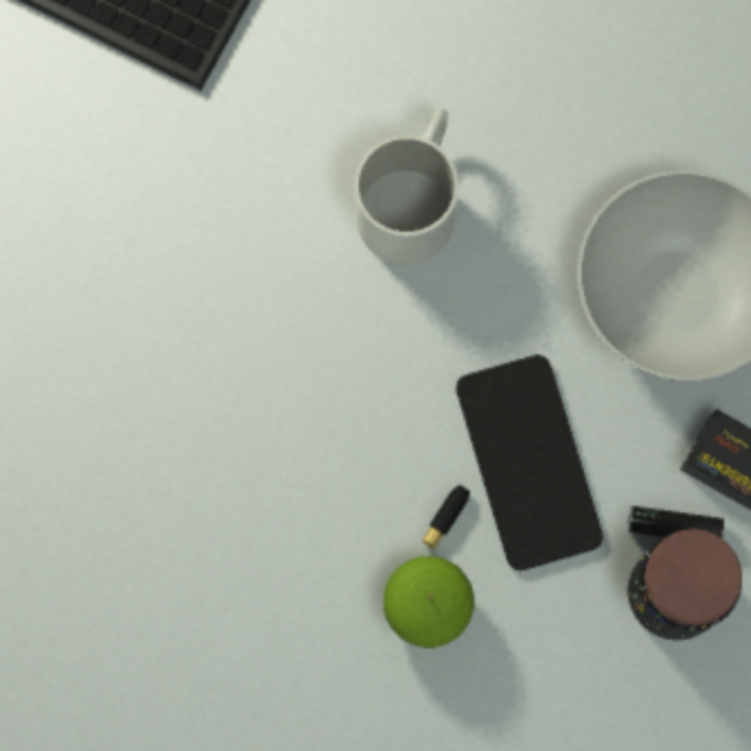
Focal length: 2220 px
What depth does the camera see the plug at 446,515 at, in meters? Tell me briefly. Around 1.67 m.
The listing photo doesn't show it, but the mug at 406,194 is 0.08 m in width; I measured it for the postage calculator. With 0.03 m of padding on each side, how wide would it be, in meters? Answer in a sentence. That comes to 0.14 m.
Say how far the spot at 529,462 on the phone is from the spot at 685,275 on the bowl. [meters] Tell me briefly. Straight line: 0.18 m.
